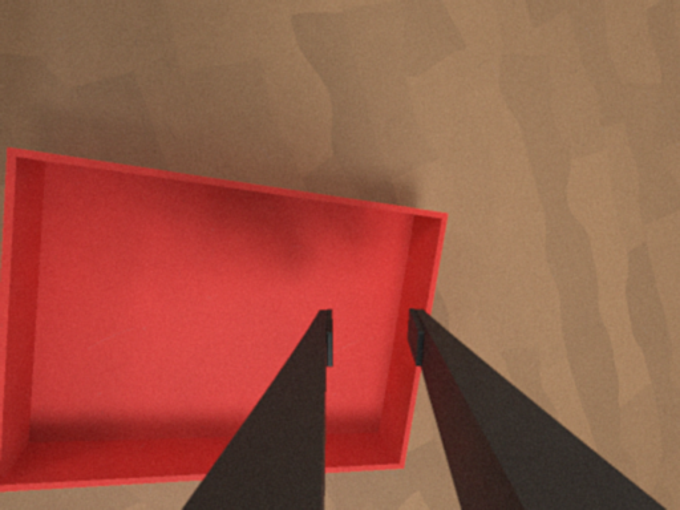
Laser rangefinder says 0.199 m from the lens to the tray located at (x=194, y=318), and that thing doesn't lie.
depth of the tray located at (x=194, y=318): 0.199 m
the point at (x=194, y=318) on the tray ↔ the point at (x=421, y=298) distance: 0.107 m
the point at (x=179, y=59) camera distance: 0.184 m
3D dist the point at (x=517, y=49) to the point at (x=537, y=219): 0.094 m
